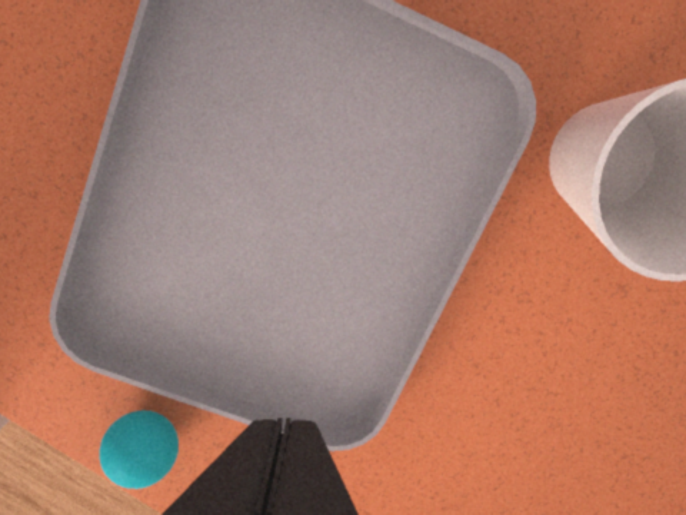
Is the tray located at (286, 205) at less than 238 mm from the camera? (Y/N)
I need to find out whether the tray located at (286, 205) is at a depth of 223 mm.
N.
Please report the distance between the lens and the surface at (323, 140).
That's 295 mm.
